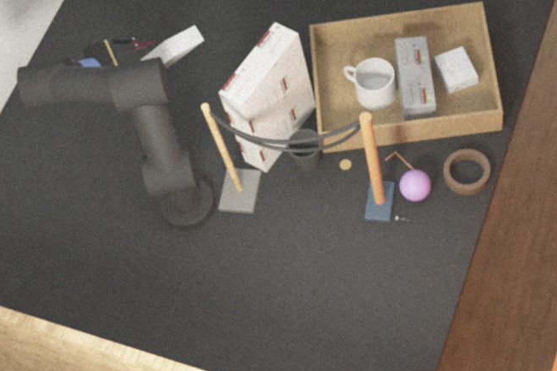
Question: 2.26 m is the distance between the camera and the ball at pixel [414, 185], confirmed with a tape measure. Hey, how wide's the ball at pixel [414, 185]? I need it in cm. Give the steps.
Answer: Depth = 226.0 cm (your figure)
Edge pixels: (400, 185), (430, 185)
Apparent size = 430 - 400 = 30 px
Focal length: about 1050 px
Actual size = depth * apparent size / focal length = 226.0 * 30 / 1050 = 6.5 cm
